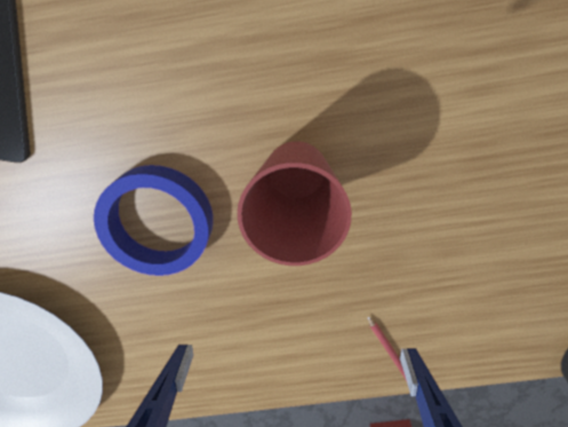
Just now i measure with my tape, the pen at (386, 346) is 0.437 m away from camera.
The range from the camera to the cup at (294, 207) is 0.358 m.
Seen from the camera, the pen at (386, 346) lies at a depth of 0.437 m.
